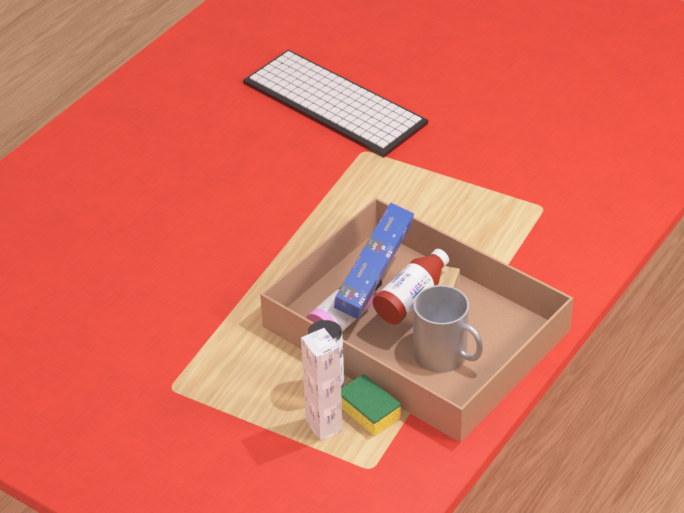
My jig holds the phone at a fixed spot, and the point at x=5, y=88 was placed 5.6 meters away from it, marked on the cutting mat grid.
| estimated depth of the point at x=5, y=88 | 5.6 meters. |
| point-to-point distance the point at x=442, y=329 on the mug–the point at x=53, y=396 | 0.8 meters. |
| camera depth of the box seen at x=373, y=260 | 3.3 meters. |
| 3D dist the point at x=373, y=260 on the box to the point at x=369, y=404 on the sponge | 0.3 meters. |
